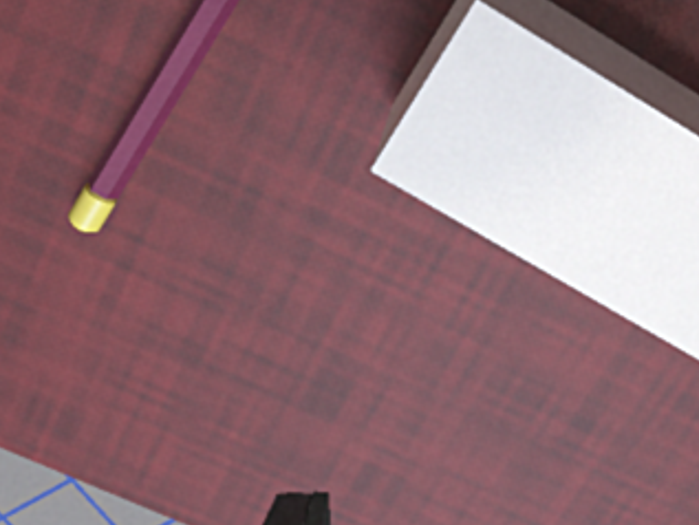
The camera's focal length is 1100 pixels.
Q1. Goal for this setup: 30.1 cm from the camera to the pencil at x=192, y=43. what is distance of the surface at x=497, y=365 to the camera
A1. 29.4 cm

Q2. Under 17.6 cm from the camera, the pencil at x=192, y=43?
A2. No

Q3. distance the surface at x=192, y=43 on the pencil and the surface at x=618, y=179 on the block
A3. 10.4 cm

